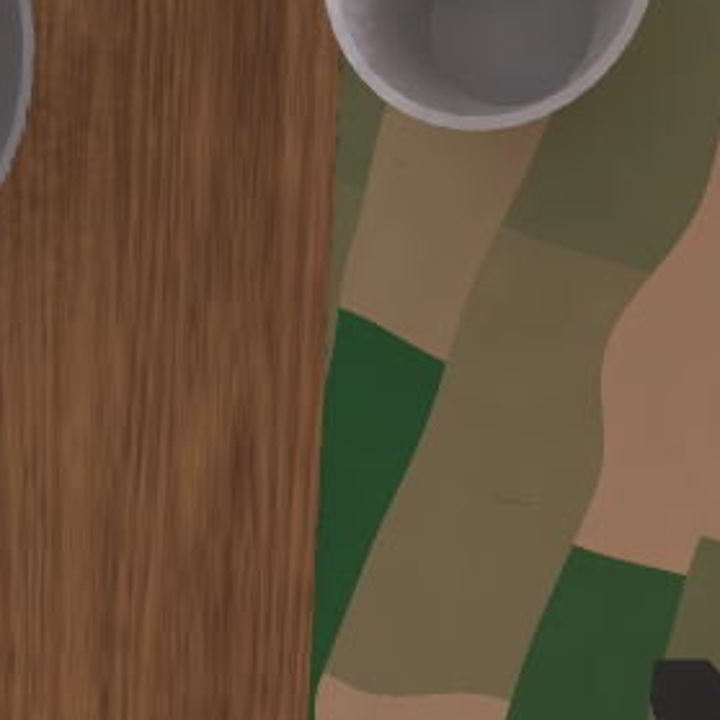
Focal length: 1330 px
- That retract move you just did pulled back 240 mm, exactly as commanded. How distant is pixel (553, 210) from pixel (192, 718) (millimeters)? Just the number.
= 193
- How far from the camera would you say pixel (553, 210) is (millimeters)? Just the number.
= 390
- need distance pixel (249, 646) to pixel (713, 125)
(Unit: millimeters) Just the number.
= 205
